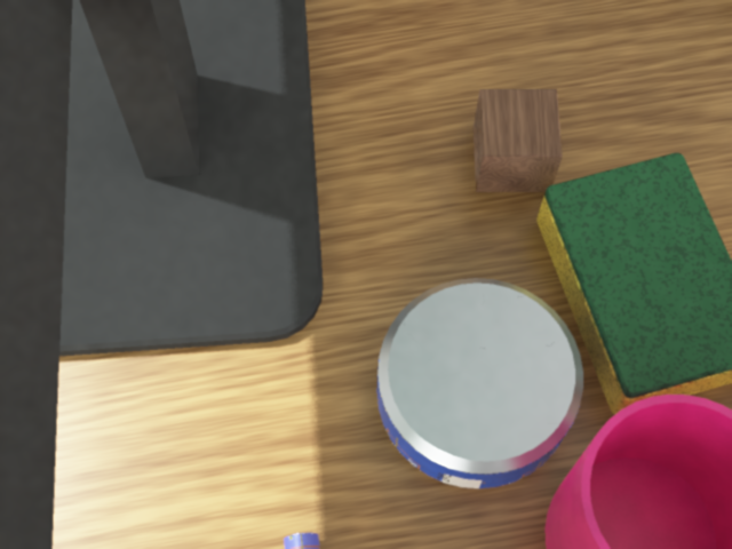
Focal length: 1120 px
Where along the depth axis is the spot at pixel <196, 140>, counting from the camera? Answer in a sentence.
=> Relative to the camera, the spot at pixel <196, 140> sits at a depth of 52.2 cm.
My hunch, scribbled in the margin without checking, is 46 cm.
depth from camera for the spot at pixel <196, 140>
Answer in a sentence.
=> The depth at the spot at pixel <196, 140> is 52.2 cm.
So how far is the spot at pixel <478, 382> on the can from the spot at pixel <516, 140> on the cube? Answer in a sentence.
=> As the crow flies, the spot at pixel <478, 382> on the can to the spot at pixel <516, 140> on the cube is 11.6 cm.
